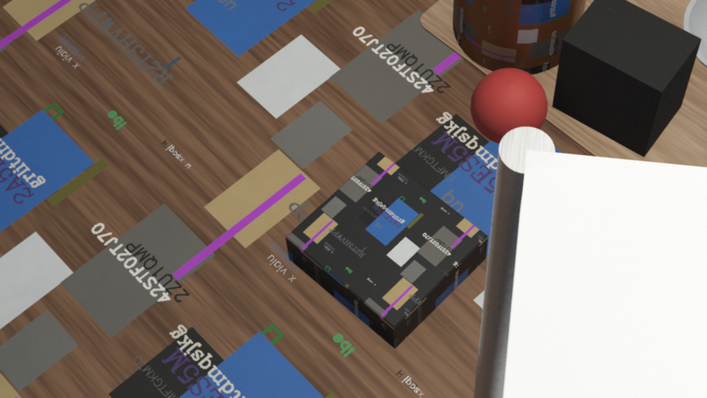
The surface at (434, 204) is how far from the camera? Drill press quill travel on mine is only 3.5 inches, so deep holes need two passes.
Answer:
About 29.9 inches.
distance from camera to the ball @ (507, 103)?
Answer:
About 30.4 inches.
